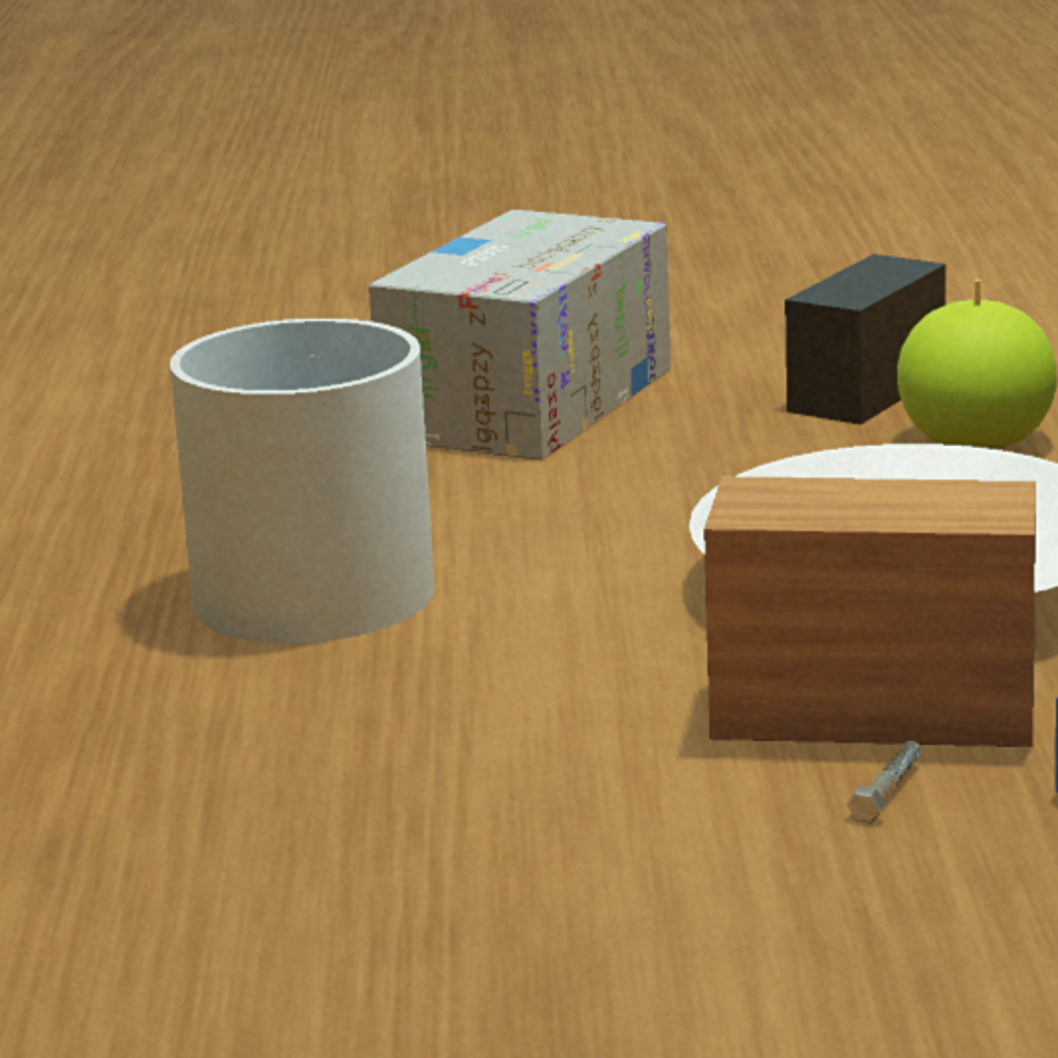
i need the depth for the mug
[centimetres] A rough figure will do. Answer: 92 cm.
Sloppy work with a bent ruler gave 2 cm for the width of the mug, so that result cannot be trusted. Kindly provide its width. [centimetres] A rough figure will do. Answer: 8 cm.
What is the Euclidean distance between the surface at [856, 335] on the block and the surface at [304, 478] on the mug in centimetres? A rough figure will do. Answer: 28 cm.
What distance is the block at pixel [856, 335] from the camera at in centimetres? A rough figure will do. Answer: 112 cm.
